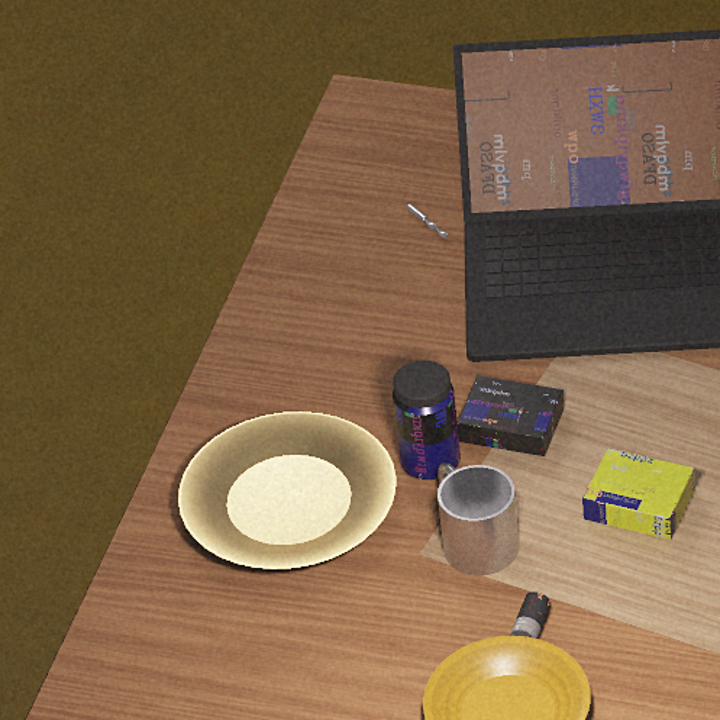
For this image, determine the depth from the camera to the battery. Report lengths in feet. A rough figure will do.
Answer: 11
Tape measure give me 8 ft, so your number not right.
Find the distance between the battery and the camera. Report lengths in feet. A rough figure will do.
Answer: 8
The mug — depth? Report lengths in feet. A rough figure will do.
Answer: 8
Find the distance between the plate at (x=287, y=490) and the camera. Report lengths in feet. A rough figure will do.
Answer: 8
